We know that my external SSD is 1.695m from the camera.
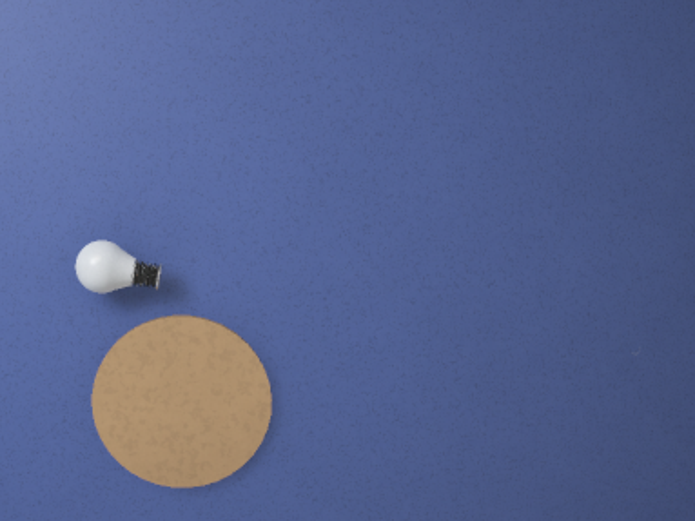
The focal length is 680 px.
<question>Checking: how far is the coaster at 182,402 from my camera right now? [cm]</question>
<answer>30.2 centimeters.</answer>
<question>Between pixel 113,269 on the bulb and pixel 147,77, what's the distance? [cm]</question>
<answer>8.9 centimeters.</answer>
